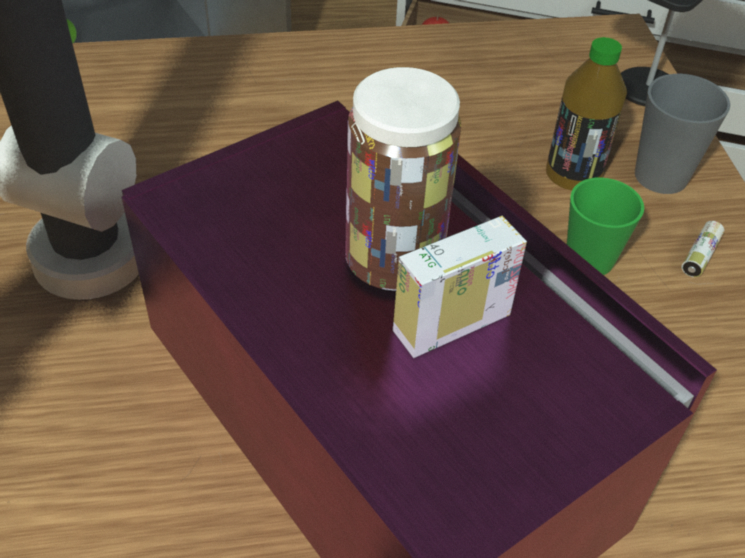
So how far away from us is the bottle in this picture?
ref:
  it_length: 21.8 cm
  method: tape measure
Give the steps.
Real size: about 21.8 cm (your figure)
Opposite edges: (567, 189), (610, 37)
Apparent size = sqrt((610 - 567)^2 + (189 - 37)^2) = 158 px
Focal length: about 920 px
Depth = focal length * real size / apparent size = 920 * 21.8 / 158 = 126.9 cm
